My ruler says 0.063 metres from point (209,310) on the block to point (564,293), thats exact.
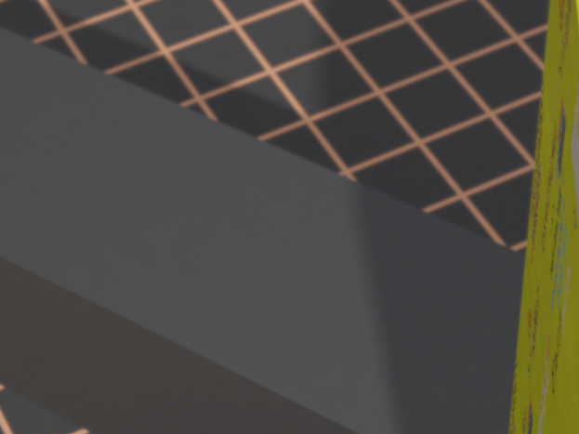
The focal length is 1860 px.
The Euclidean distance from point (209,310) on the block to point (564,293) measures 0.063 metres.
